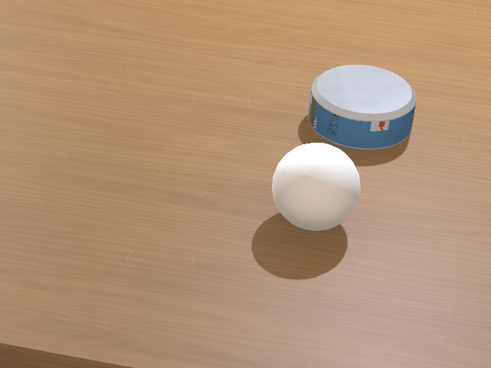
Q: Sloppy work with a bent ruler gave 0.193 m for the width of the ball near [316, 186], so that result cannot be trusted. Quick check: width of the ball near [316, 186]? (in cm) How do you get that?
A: Depth ≈ 95.1 cm
Edge pixels: (285, 217), (347, 155)
Span in pixels = sqrt((347 - 285)^2 + (217 - 155)^2) = 88 px
Focal length ≈ 1330 px
Real span = depth * span in pixels / focal length = 95.1 * 88 / 1330 = 6.3 cm
